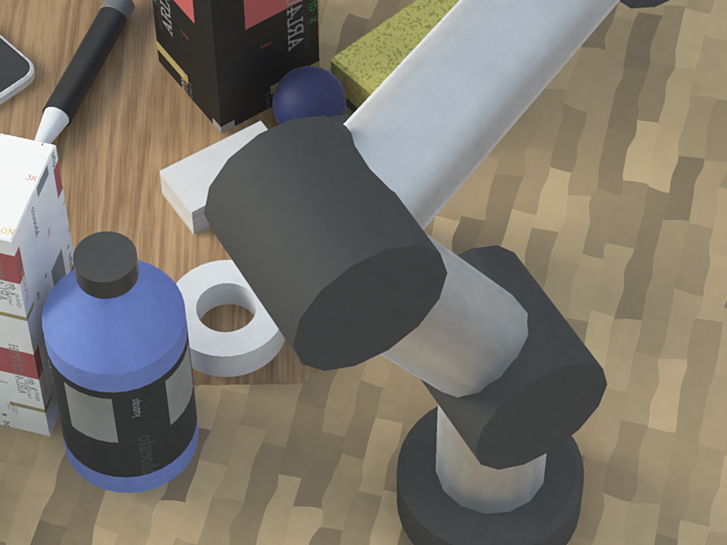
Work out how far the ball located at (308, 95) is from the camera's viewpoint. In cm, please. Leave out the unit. 137
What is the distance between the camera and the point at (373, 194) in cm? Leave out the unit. 98.9
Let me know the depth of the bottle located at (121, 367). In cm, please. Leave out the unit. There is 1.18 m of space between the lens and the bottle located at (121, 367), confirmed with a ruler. 118
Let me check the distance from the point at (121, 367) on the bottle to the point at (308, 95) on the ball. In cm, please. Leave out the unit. 25.5
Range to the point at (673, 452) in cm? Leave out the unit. 128
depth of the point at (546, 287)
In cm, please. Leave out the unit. 134.3
